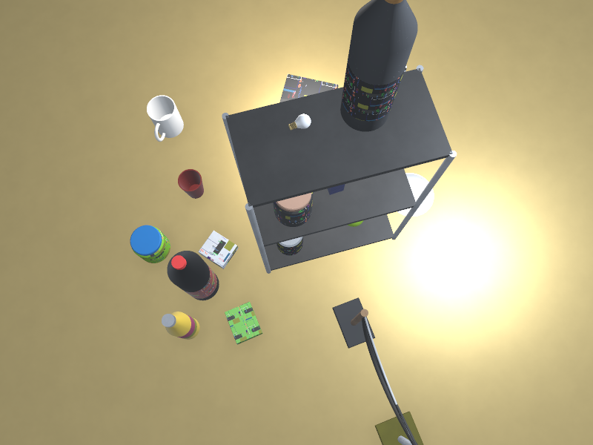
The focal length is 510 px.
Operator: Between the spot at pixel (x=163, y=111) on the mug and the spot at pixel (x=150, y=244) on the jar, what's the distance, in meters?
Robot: 0.437
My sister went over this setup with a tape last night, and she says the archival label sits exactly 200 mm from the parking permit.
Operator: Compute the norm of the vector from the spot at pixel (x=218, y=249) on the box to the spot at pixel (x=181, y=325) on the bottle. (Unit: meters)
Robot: 0.267
